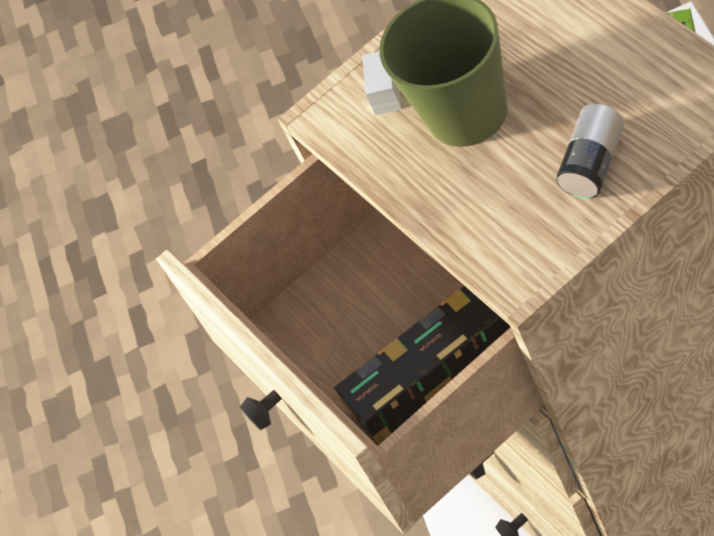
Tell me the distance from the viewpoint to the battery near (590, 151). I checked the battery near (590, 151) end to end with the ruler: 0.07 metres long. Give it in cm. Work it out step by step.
True size = 7.0 cm (your figure)
Edges: (573, 194), (607, 107)
Size in the image = √((607 - 573)² + (194 - 107)²) = 93 px
Focal length ≈ 1890 px
Depth = focal length · true size / size in the image = 1890 · 7.0 / 93 = 142.3 cm
